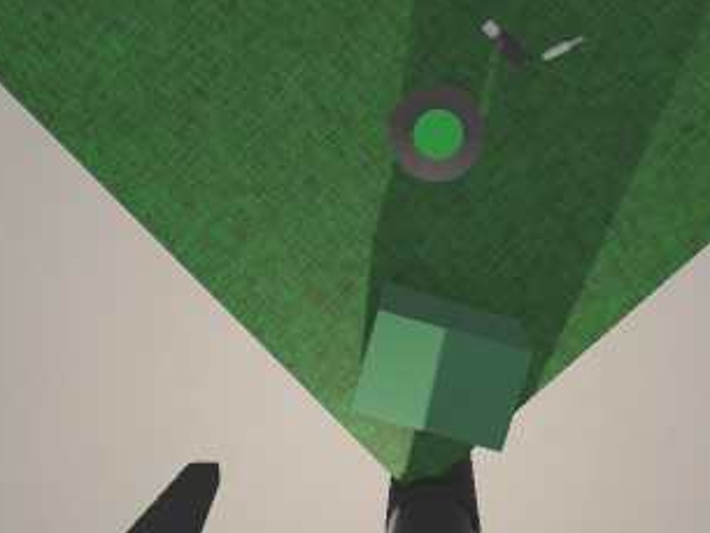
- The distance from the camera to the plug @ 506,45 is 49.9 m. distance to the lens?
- Roughly 49.9 centimetres. The 49.9 m figure must have the wrong number or unit.
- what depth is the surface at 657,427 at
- about 139 centimetres
